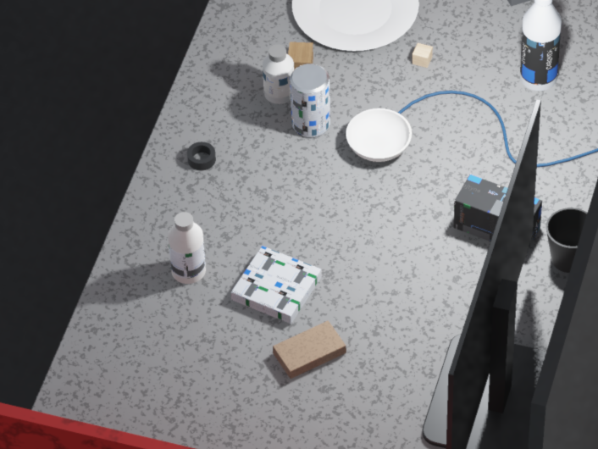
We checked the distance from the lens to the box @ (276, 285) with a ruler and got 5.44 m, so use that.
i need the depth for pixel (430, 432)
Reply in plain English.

5.23 m from the camera.

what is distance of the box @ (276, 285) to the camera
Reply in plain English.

5.44 m from the camera.

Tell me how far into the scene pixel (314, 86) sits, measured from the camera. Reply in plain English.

That's 5.6 m.

